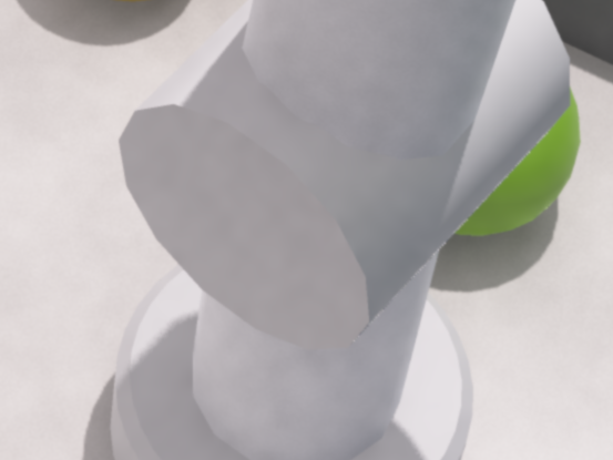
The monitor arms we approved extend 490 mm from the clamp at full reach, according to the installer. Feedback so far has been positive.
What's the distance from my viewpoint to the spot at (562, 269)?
about 1010 mm
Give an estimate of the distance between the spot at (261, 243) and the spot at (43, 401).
about 180 mm
